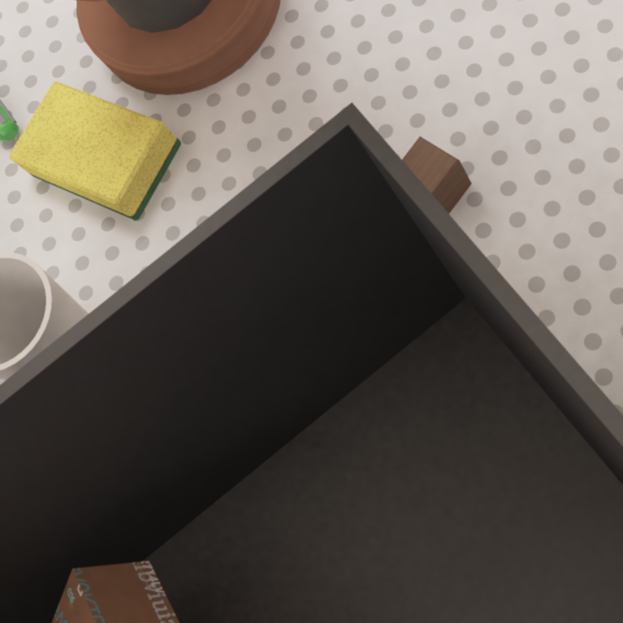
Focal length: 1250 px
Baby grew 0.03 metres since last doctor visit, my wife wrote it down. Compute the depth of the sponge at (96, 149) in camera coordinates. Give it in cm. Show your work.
True size ≈ 9.0 cm
Edges: (30, 120), (161, 177)
Apparent size = √((161 - 30)² + (177 - 120)²) = 143 px
Distance = focal length · true size / apparent size = 1250 · 9.0 / 143 = 78.7 cm
